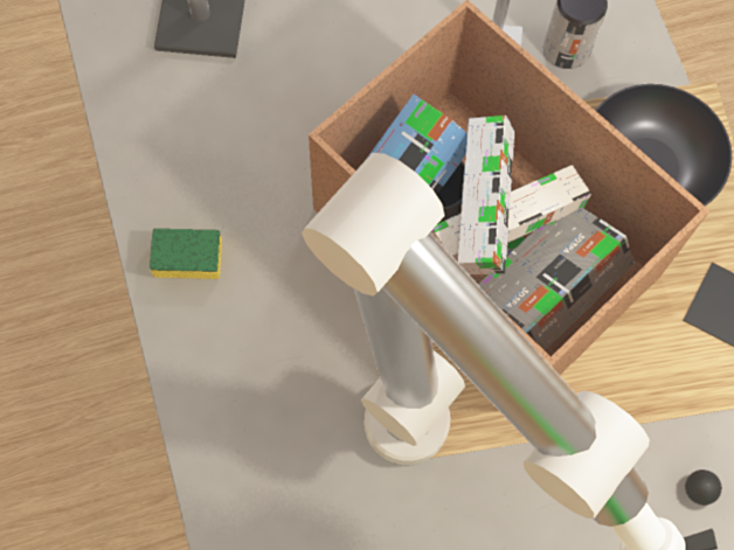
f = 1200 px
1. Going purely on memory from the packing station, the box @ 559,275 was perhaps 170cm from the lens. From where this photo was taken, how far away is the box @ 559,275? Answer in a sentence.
Relative to the camera, the box @ 559,275 sits at a depth of 143.5cm.
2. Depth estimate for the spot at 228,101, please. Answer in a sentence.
The spot at 228,101 is at a depth of 163cm.
